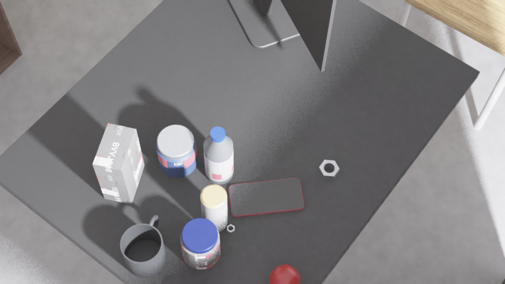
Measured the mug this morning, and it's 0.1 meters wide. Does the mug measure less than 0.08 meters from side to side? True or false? False
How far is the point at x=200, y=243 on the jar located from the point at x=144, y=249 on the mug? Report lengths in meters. I get 0.18 meters.
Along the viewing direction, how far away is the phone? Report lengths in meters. The camera is 1.91 meters from the phone.
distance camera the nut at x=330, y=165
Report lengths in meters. It's 1.96 meters away.
